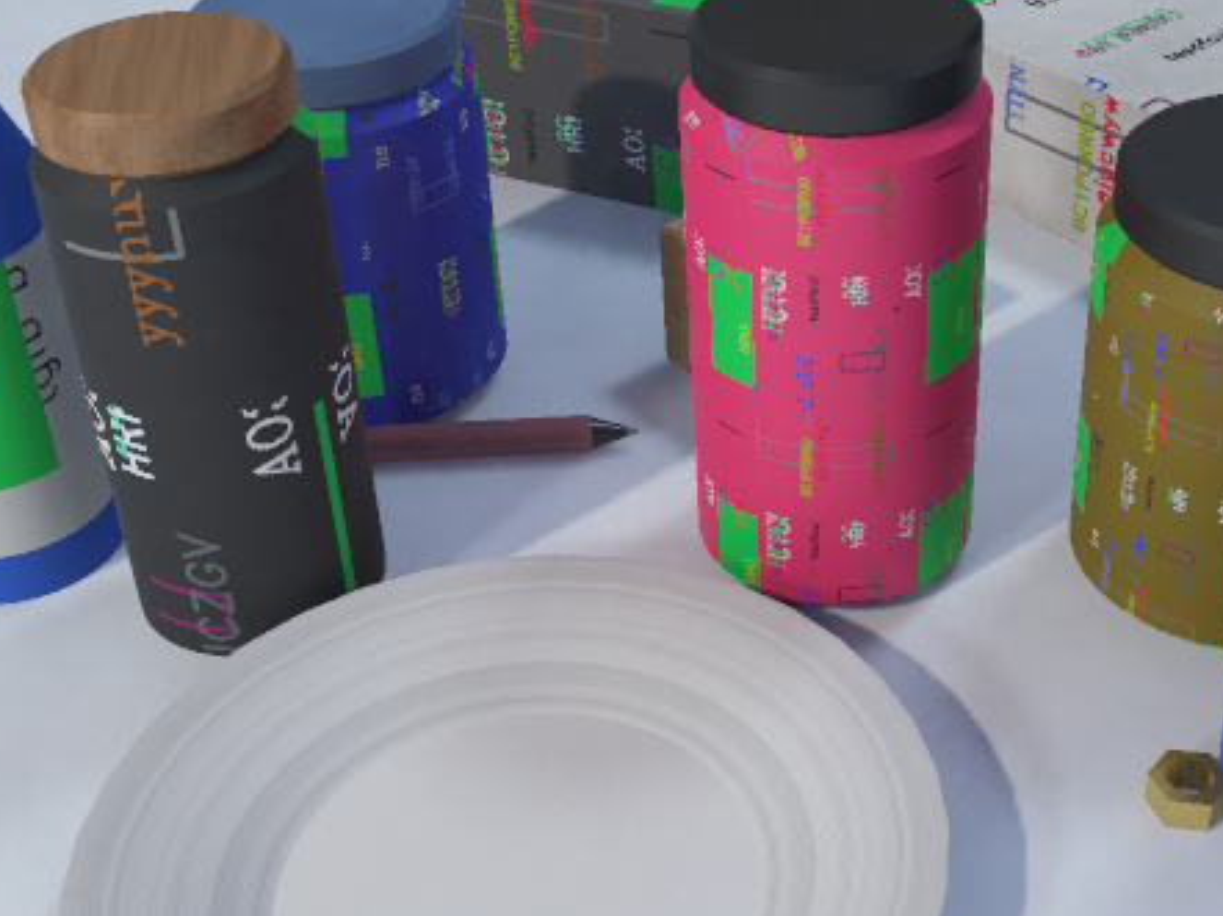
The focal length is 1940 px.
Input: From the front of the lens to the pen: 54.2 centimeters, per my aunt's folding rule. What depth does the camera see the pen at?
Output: 54.2 centimeters.
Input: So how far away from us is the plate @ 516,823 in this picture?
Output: 42.9 centimeters.
